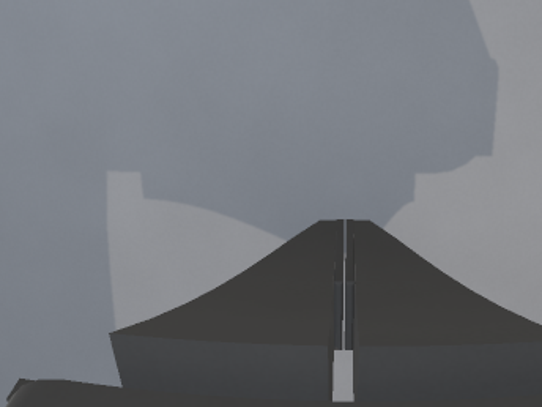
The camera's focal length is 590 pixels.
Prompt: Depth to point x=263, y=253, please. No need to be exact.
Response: 15 cm.

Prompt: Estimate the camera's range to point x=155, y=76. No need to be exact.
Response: 13 cm.

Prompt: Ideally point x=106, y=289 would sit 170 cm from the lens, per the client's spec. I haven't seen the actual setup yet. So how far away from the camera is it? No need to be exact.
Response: 16 cm.

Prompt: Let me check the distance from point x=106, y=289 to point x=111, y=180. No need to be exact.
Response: 3 cm.

